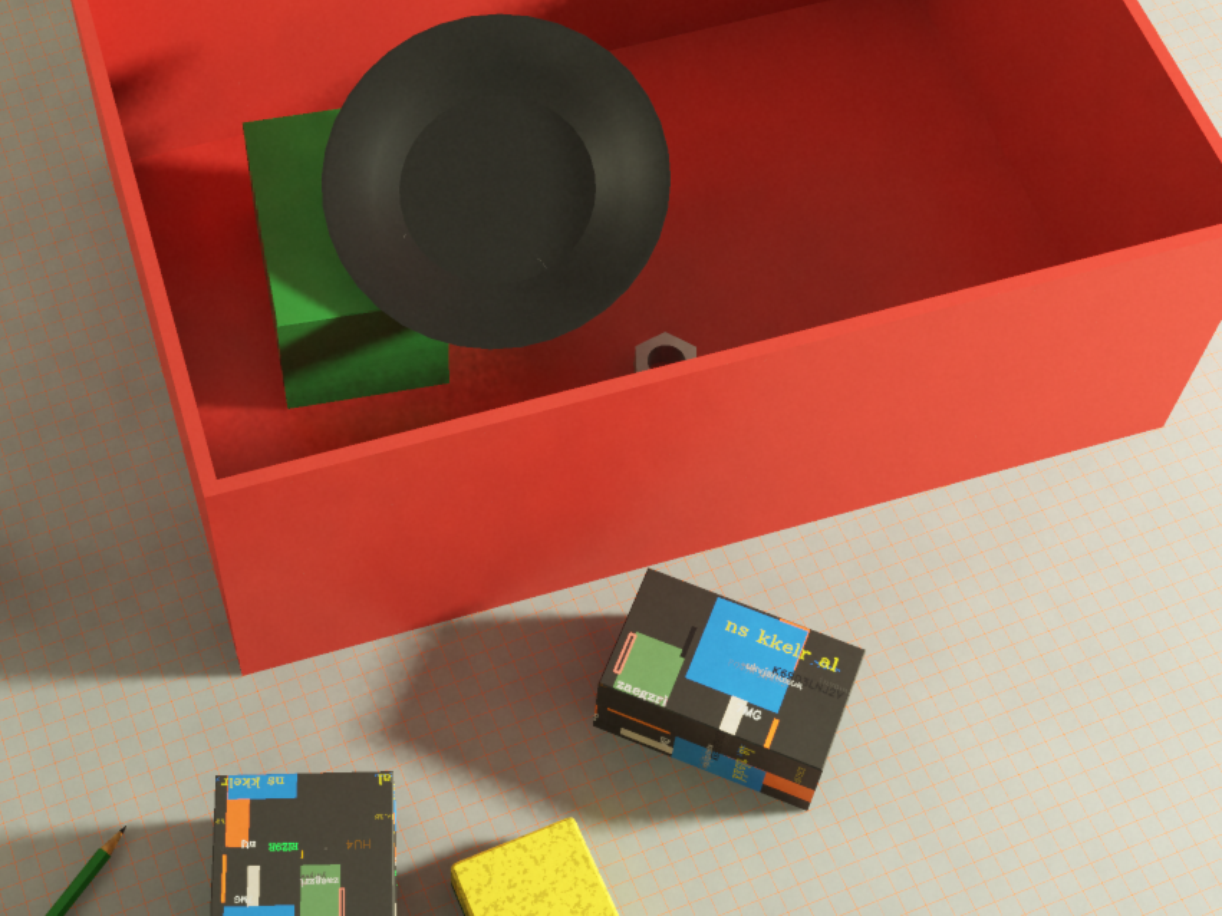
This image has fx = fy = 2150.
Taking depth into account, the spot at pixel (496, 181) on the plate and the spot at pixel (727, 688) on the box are 13.3 inches apart.
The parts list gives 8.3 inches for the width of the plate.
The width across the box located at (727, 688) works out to 5.2 inches.
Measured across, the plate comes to 8.3 inches.
